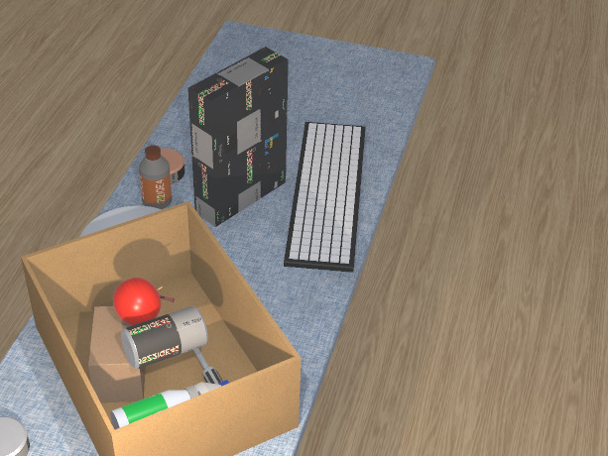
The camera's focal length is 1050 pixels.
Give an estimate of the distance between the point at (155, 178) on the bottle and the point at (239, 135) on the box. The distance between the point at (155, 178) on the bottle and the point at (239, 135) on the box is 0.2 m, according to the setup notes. 0.2 m
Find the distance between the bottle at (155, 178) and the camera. 2.04 m
